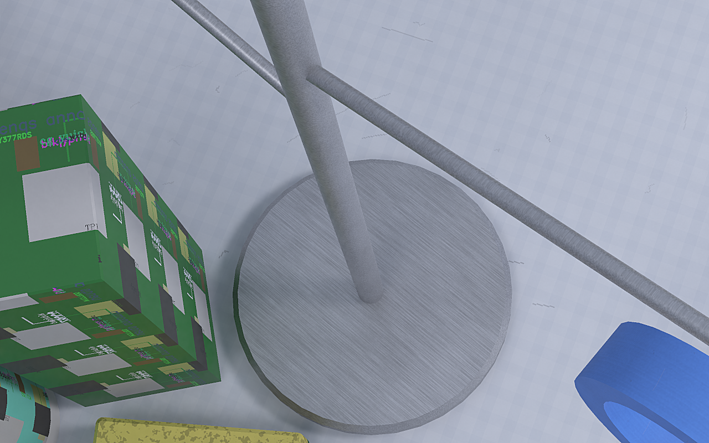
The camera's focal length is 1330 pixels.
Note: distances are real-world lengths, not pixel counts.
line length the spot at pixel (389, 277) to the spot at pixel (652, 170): 140 millimeters
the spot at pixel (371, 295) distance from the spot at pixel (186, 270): 86 millimeters
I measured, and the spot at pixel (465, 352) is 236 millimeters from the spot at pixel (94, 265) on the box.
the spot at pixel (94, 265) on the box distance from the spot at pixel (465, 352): 236 millimeters
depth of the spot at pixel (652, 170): 653 millimeters
